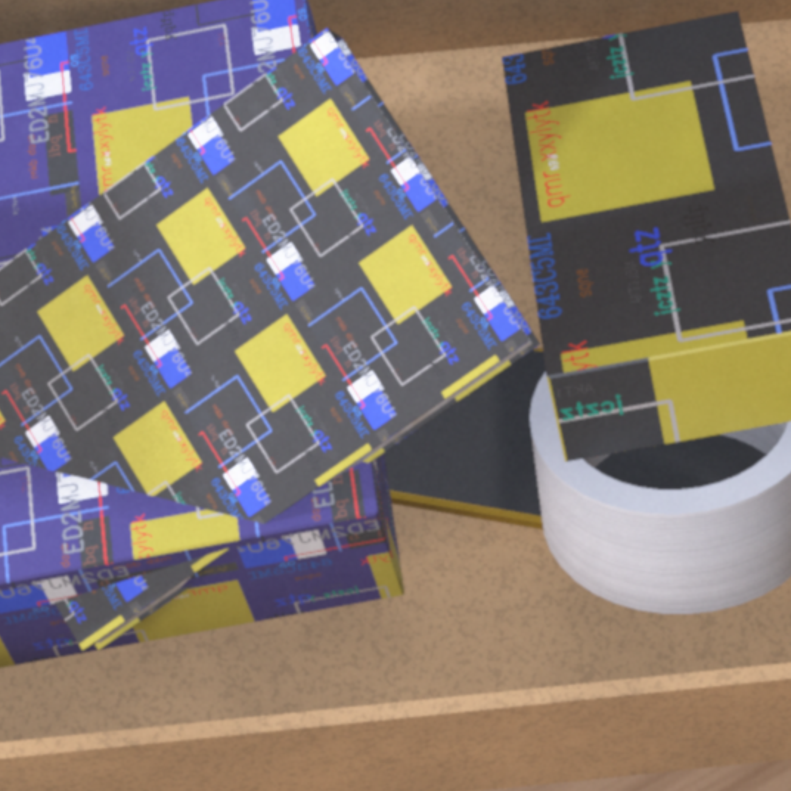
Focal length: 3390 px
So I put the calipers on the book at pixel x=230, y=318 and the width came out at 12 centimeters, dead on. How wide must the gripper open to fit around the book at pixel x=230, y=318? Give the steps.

True size ~ 12.0 cm (given)
Answer: 12.0 cm
